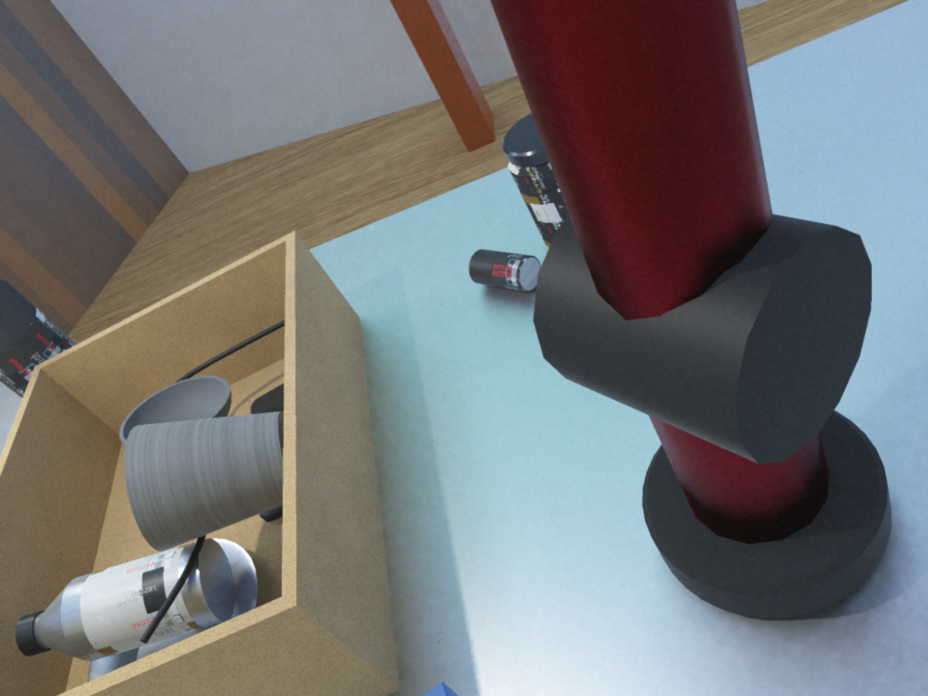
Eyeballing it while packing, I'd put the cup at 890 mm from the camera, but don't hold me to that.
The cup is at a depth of 527 mm.
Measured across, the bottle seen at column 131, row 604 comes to 59 mm.
